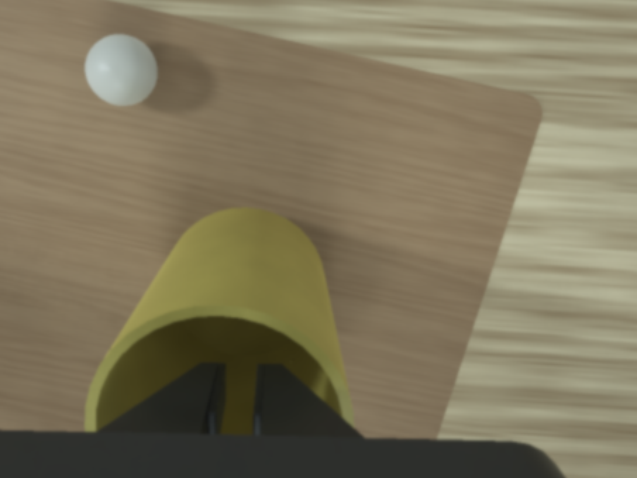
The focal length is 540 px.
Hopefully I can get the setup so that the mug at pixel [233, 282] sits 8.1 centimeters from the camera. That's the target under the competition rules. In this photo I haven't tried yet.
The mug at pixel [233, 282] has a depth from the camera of 15.7 centimeters.
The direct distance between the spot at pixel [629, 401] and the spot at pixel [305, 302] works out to 20.4 centimeters.
